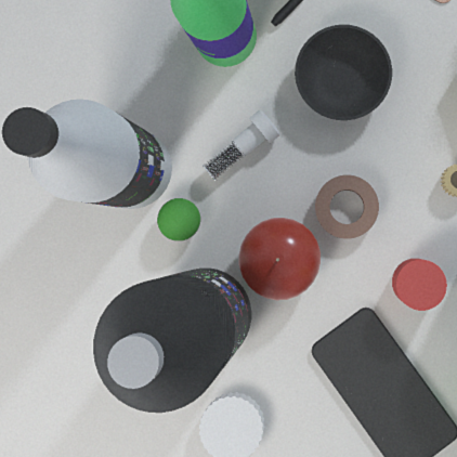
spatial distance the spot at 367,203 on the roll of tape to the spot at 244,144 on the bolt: 127 millimetres
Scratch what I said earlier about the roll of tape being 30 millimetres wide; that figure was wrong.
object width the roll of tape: 58 millimetres
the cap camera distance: 790 millimetres
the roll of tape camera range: 816 millimetres
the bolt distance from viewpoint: 816 millimetres
